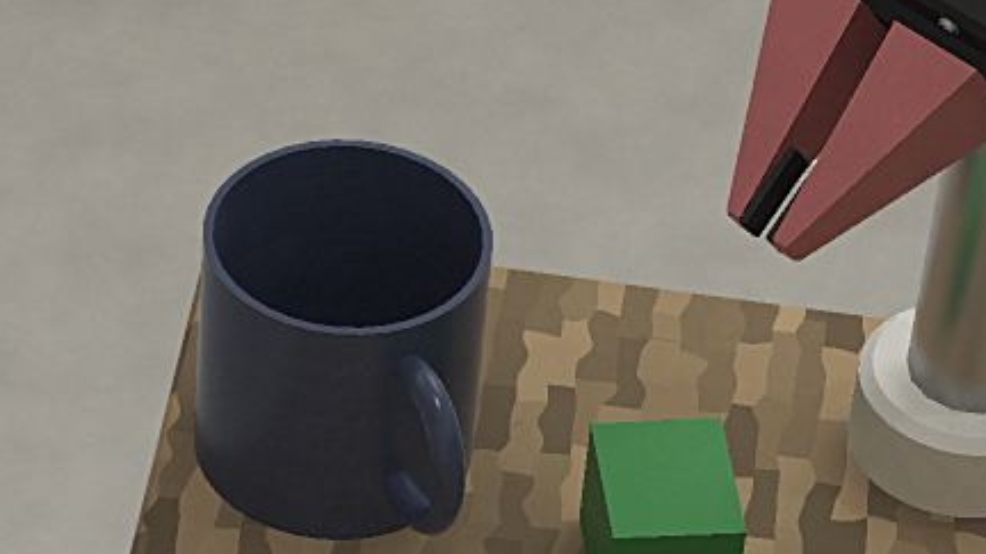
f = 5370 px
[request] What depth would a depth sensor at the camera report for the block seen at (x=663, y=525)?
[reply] The block seen at (x=663, y=525) sits about 5.4 ft away.
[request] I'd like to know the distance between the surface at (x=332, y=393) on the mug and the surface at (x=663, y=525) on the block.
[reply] Looks like 0.4 ft.
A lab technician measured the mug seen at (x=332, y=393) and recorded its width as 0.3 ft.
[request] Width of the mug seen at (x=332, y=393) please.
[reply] 0.3 ft wide.
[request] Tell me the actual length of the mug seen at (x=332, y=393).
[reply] 0.4 ft end to end.
